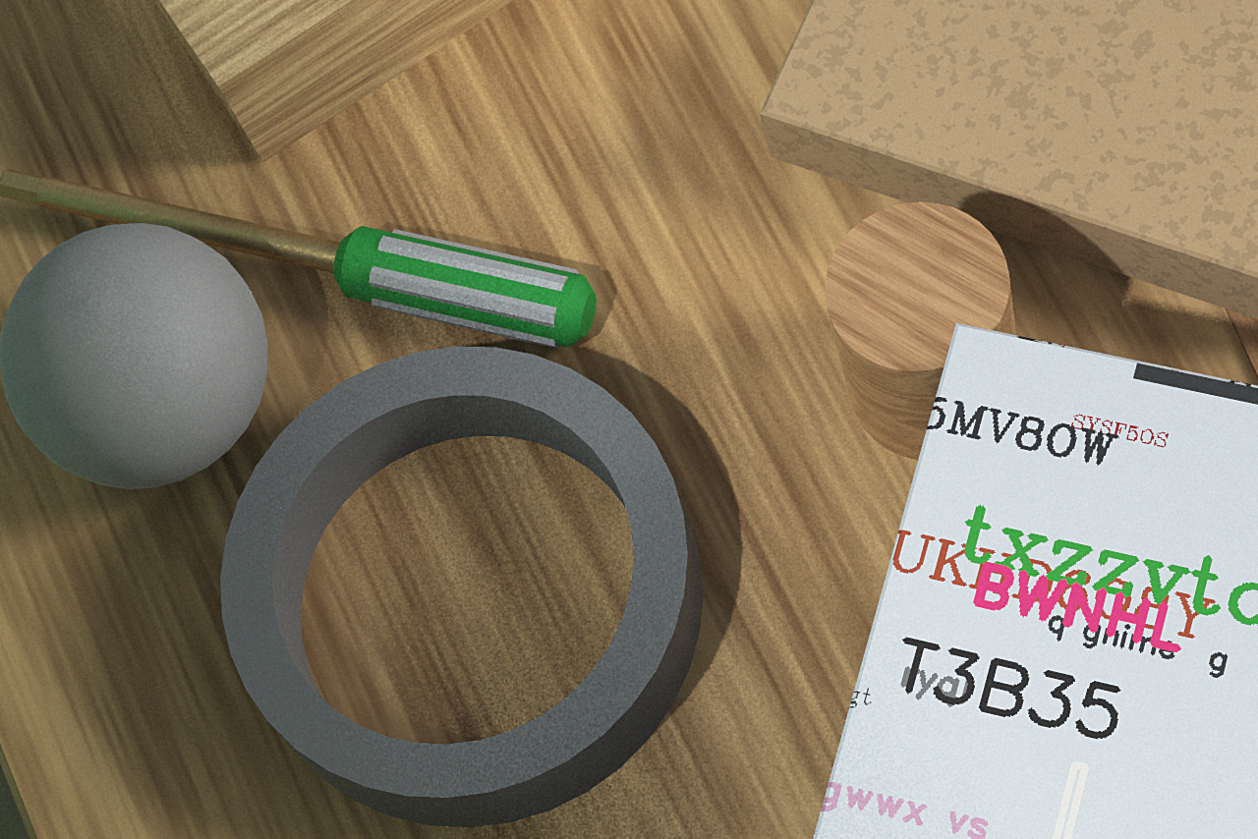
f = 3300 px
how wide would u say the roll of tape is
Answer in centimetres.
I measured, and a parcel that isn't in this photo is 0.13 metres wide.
9.7
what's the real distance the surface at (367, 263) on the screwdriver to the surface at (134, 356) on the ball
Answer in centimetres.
6.4
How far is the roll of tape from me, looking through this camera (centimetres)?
70.5
